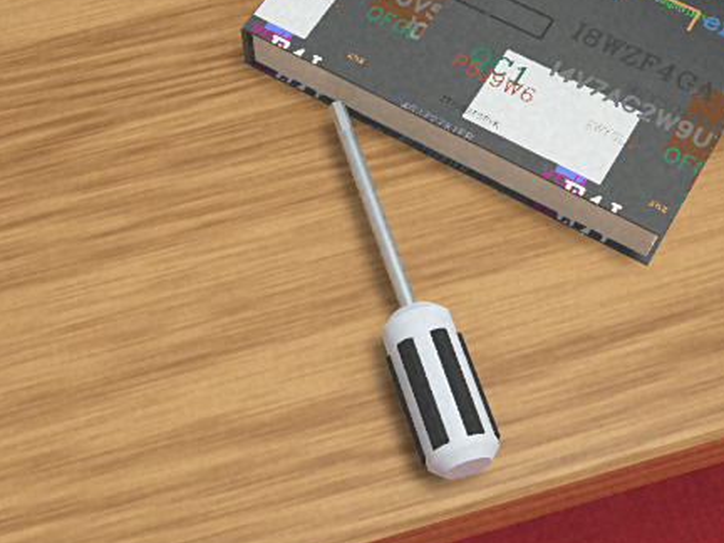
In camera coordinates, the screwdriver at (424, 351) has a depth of 12in.
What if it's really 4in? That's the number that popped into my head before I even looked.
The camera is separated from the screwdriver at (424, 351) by 12in.
